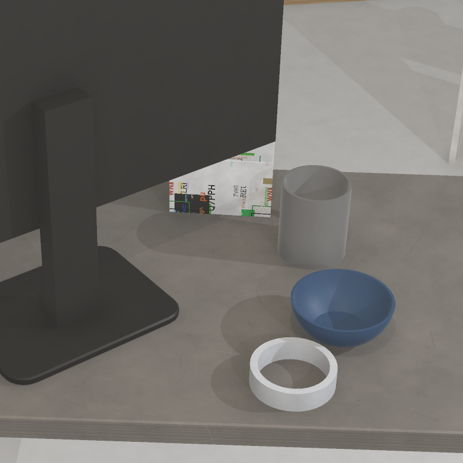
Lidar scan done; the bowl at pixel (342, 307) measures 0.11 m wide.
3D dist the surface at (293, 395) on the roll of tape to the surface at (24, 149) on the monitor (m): 0.36
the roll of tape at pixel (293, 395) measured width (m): 0.09
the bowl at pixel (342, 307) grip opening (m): 0.11
